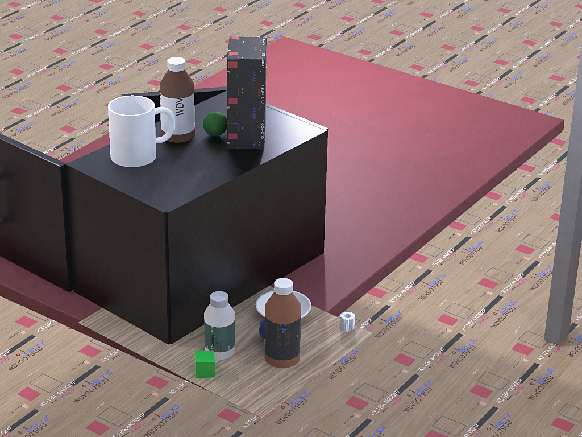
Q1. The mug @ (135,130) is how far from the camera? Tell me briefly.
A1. The mug @ (135,130) is at a depth of 241 cm.

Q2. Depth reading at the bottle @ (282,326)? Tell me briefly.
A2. The camera depth at the bottle @ (282,326) is 235 cm.

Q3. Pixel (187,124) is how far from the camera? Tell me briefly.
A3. Pixel (187,124) has a depth from the camera of 251 cm.

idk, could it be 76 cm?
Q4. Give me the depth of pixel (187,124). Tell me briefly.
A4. Pixel (187,124) has a depth from the camera of 251 cm.

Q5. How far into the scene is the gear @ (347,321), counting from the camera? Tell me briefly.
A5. The gear @ (347,321) is at a depth of 248 cm.

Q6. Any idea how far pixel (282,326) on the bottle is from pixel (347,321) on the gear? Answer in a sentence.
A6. A straight line from pixel (282,326) on the bottle to pixel (347,321) on the gear would be 16 cm long.

